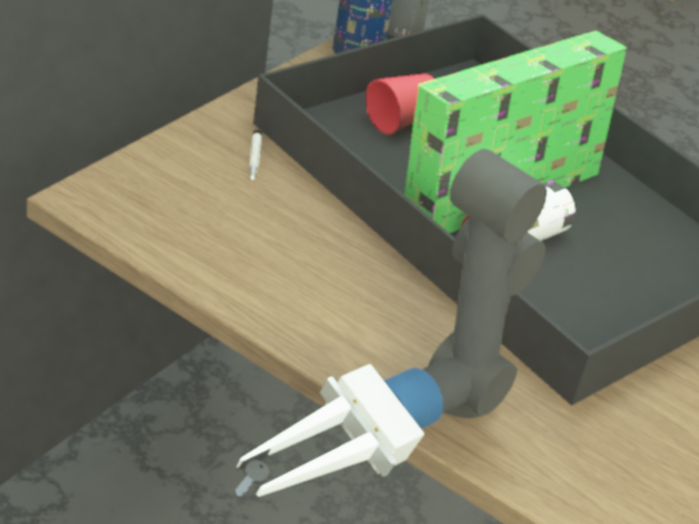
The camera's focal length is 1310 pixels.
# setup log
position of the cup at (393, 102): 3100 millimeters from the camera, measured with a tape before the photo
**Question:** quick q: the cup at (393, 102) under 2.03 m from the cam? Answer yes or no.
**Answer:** no

